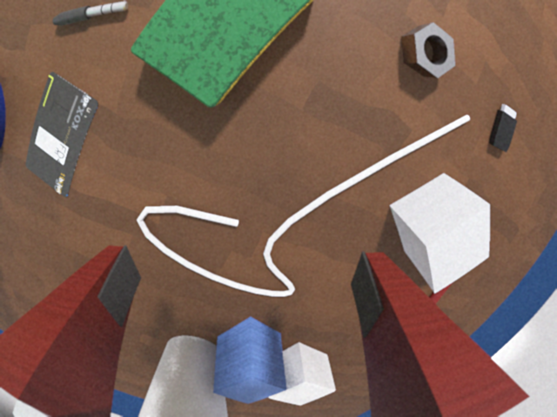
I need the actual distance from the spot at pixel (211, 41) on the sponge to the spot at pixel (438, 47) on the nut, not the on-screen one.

~0.143 meters

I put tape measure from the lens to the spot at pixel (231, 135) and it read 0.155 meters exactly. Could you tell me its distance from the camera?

0.155 meters

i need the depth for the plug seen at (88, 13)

~0.097 meters

